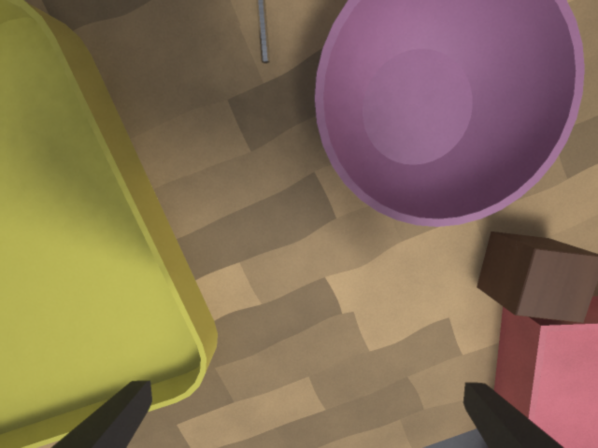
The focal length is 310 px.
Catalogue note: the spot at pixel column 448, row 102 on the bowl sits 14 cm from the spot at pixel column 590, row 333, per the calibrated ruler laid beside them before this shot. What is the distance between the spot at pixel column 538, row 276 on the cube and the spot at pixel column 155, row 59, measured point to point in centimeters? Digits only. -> 18.3
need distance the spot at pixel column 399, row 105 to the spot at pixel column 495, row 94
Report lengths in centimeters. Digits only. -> 3.9
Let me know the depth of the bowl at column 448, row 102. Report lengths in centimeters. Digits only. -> 13.5
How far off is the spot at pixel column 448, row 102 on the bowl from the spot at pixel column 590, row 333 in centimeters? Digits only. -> 14
